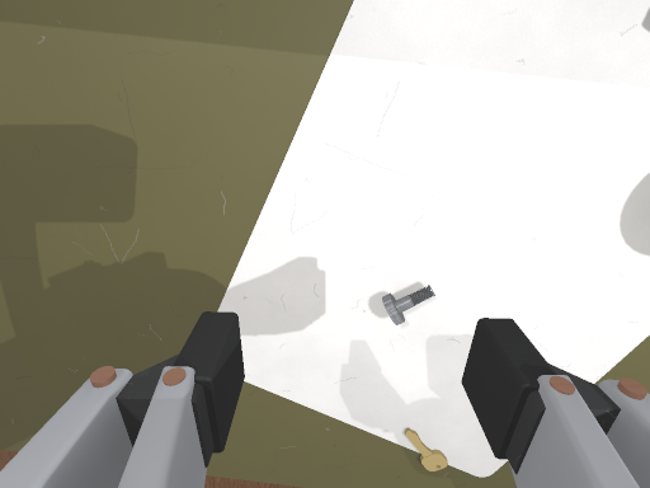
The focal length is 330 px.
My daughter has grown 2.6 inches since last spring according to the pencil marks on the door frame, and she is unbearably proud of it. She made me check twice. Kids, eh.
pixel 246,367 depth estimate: 9.5 inches
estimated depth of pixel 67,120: 7.2 inches
